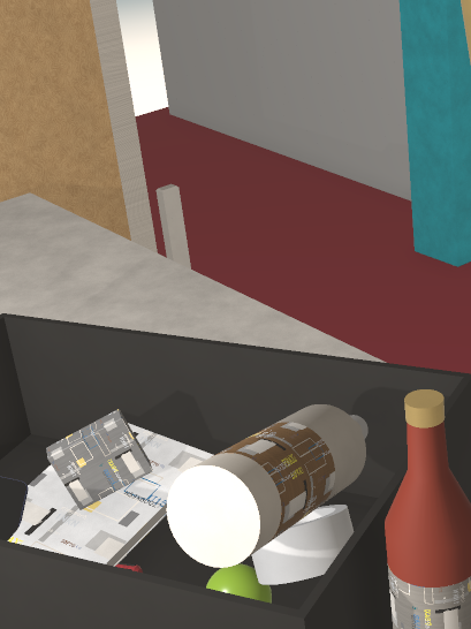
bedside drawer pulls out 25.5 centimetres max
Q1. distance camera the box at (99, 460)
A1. 130.4 centimetres

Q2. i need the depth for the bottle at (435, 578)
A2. 96.9 centimetres

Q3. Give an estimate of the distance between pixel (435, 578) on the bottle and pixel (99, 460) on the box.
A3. 45.4 centimetres

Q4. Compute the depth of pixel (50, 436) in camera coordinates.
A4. 156.6 centimetres

